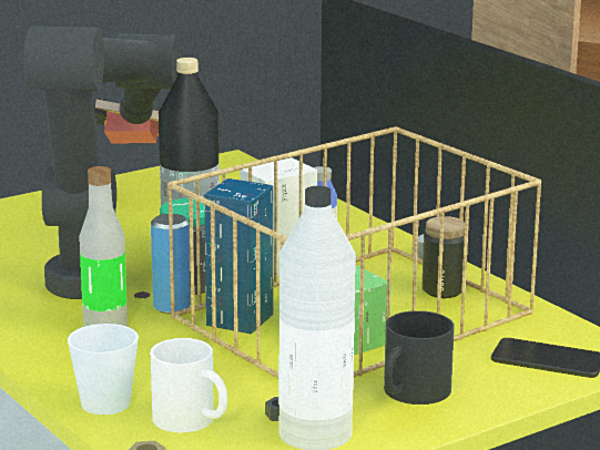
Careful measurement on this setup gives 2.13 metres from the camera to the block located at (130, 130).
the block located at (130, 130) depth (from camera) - 2.13 metres
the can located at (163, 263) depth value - 1.76 metres
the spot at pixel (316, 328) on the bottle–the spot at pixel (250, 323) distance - 0.28 metres
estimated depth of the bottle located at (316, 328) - 1.46 metres
